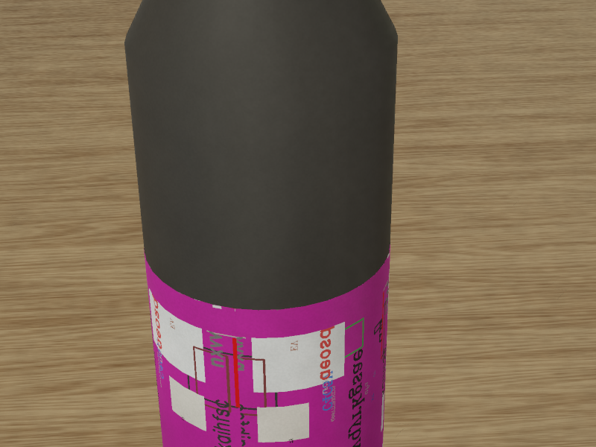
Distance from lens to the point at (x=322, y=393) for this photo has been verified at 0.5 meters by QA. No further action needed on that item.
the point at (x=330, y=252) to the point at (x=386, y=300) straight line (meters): 0.066
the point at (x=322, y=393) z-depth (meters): 0.5
